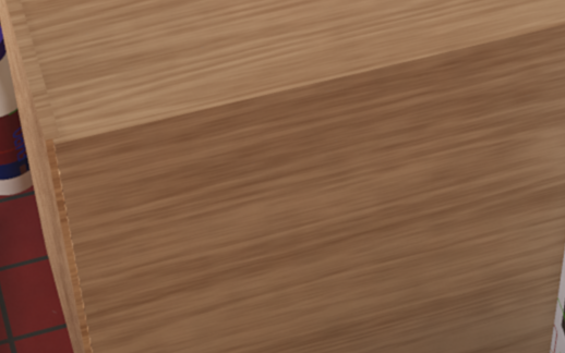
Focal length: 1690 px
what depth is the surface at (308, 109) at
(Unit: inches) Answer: 30.8
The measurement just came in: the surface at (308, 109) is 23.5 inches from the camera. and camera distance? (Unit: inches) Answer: 23.5
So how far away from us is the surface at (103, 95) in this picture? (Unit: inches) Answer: 23.1
